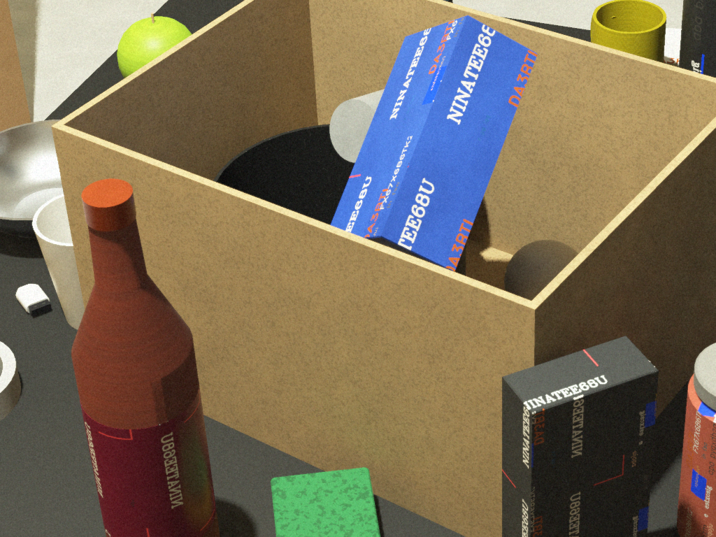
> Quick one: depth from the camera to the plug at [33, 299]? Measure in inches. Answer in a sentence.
Along the camera's viewing axis, the plug at [33, 299] is 55.5 in out.
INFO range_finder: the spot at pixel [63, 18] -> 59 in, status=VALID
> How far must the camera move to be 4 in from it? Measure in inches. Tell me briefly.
That comes to 55 in.
